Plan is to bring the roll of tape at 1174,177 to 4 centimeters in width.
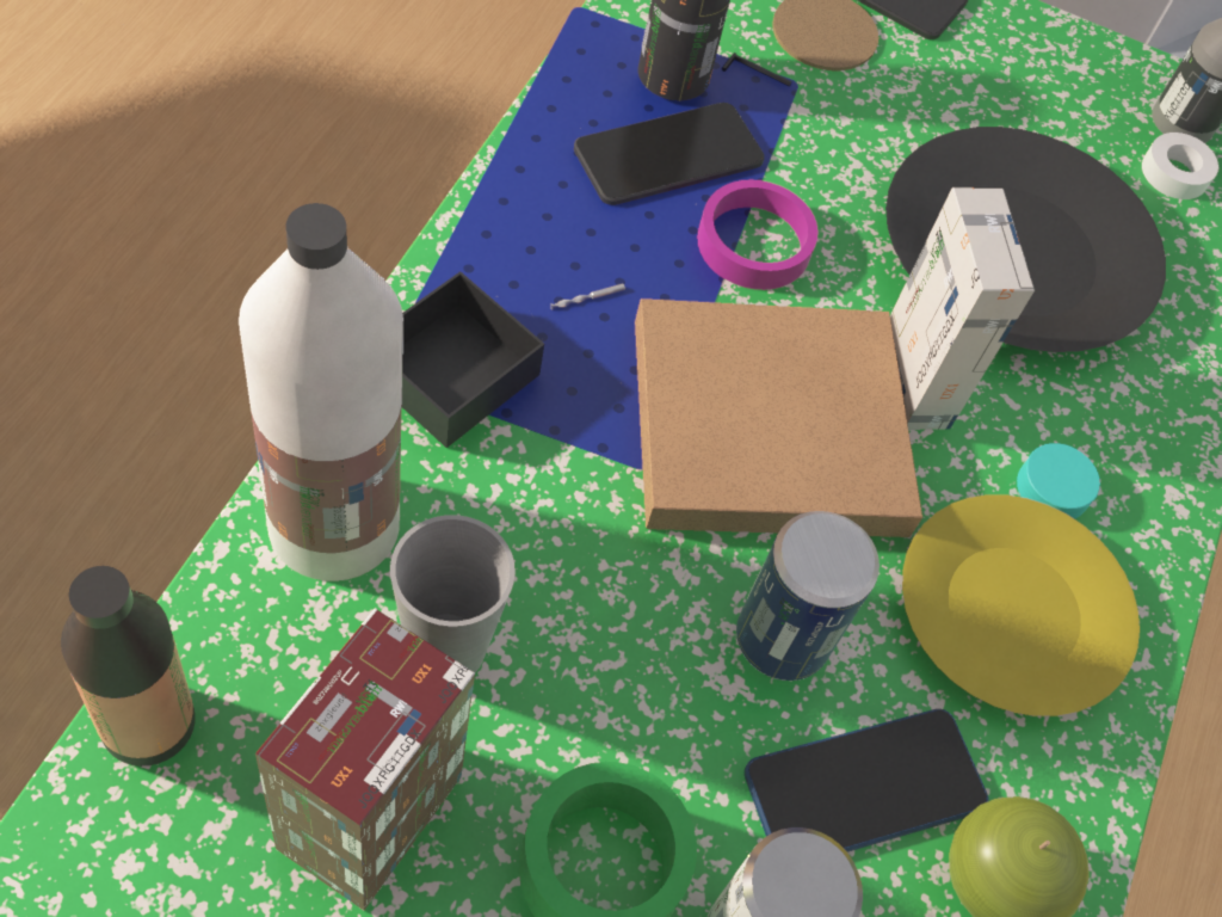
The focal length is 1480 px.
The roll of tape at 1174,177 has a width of 5.7 centimeters.
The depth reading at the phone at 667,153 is 120.9 centimeters.
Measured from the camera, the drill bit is 112.9 centimeters away.
